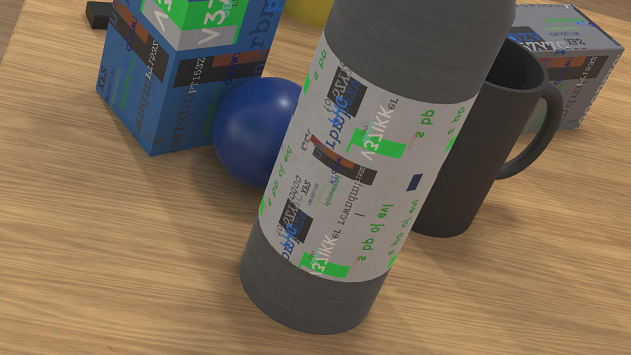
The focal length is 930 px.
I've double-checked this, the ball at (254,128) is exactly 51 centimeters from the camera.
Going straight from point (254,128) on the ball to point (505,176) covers 18.1 centimeters.
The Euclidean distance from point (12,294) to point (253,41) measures 19.6 centimeters.
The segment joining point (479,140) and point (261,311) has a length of 15.8 centimeters.
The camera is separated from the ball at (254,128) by 51 centimeters.
